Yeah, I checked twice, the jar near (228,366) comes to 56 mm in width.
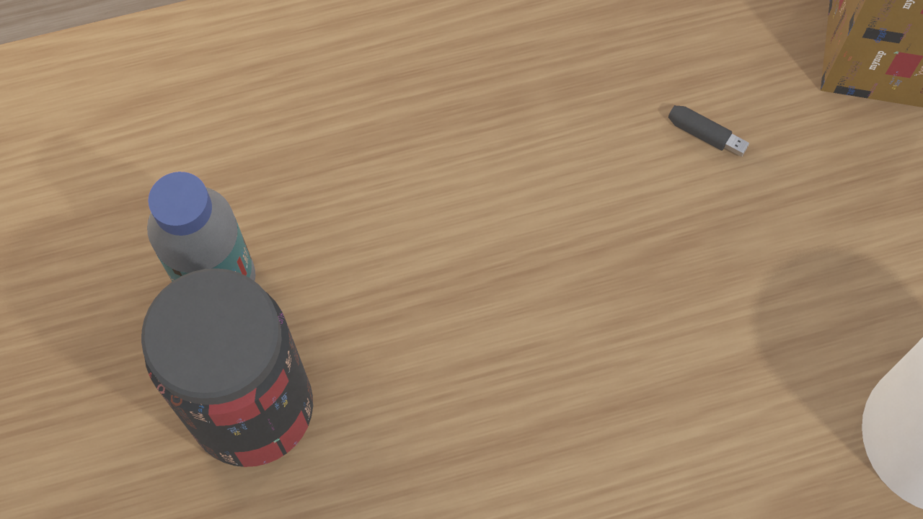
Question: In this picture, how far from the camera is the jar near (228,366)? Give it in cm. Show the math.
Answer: Actual size ≈ 5.6 cm (your figure)
Opposite edges: (161, 395), (293, 342)
Apparent size = √((293 - 161)² + (395 - 342)²) = 142 px
Focal length ≈ 1340 px
Depth = focal length × actual size / apparent size = 1340 × 5.6 / 142 = 52.8 cm
